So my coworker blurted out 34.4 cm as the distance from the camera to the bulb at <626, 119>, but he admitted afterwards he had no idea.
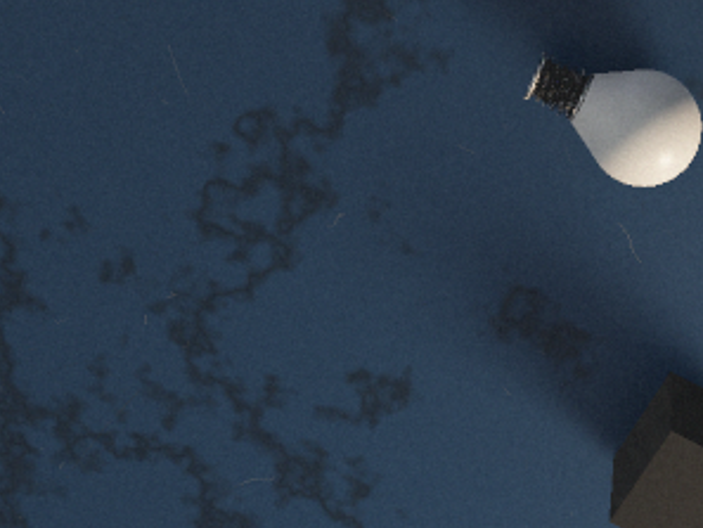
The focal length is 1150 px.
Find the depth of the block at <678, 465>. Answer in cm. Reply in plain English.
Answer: Roughly 37.5 centimetres from the viewpoint.
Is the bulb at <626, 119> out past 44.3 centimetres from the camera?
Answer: no
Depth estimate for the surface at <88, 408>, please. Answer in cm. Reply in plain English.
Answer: 47.5 centimetres, roughly.
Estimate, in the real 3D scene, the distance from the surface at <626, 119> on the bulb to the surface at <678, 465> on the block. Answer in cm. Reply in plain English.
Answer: Estimated: 12 centimetres.
